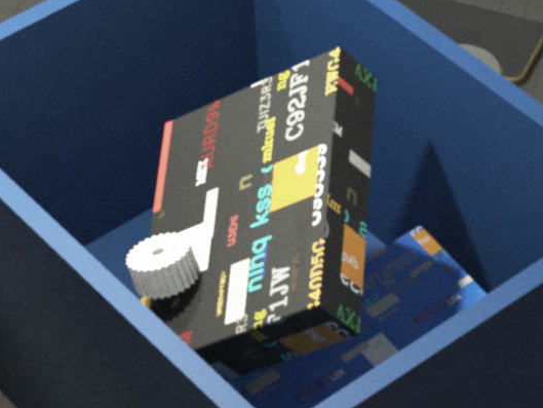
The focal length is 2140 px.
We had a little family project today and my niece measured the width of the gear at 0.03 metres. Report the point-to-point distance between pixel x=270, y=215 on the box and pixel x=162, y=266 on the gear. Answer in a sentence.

It comes to 0.05 metres.

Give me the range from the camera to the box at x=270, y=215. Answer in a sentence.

The camera is 0.98 metres from the box at x=270, y=215.

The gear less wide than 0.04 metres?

yes

